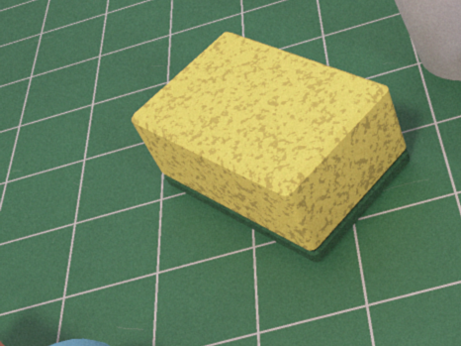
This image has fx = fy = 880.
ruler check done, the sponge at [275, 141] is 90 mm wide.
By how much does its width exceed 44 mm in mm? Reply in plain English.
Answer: It works out to 46 mm.
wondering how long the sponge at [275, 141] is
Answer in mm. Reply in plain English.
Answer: 127 mm.
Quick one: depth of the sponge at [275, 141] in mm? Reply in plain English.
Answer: That's 414 mm.
